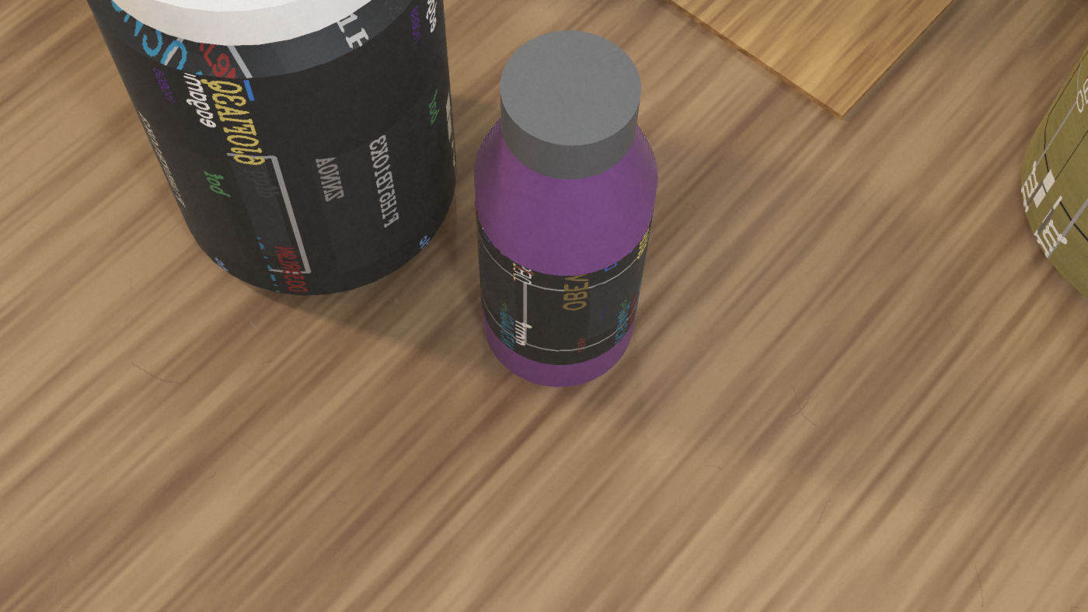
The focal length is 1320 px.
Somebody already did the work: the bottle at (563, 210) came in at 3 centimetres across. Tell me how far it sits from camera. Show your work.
Real size = 3.0 cm (as stated)
Opposite edges: (476, 208), (653, 208)
Apparent size = 653 - 476 = 177 px
Depth = focal length · real size / apparent size = 1320 · 3.0 / 177 = 22.4 cm
